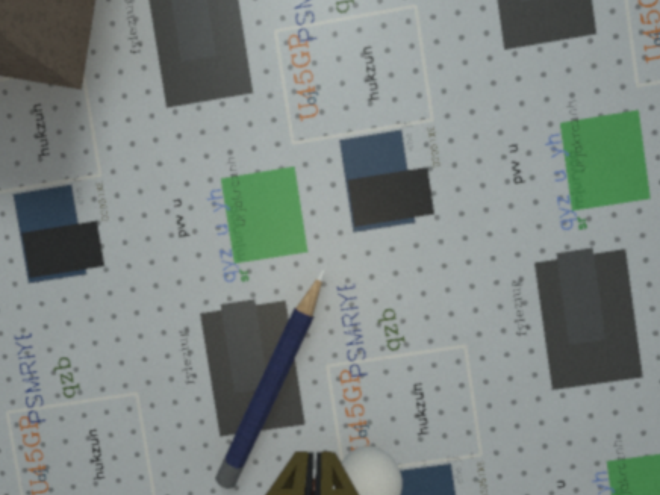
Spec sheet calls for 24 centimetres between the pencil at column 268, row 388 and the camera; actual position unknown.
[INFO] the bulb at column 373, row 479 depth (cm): 16.5
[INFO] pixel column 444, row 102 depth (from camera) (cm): 19.6
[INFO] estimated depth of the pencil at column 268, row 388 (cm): 18.2
